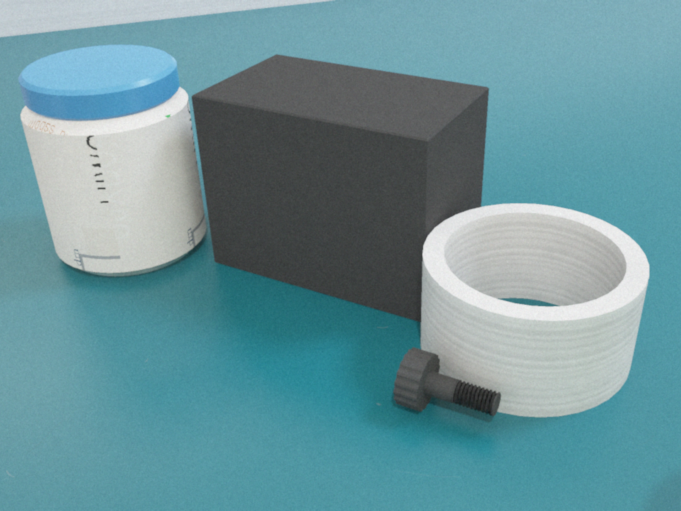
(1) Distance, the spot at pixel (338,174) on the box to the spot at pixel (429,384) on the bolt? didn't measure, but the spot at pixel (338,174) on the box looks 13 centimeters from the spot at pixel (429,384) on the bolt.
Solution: roughly 10.4 centimeters
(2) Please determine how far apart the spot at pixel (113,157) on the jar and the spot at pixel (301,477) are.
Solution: roughly 17.9 centimeters
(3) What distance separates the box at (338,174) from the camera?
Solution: roughly 35 centimeters
